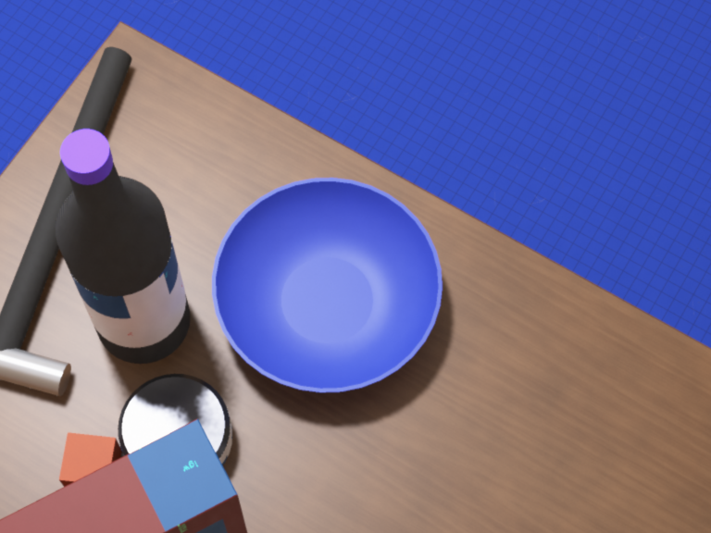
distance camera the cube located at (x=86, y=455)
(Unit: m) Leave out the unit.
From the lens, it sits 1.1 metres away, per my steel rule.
1.1
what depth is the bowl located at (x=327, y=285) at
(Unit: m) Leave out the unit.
1.189
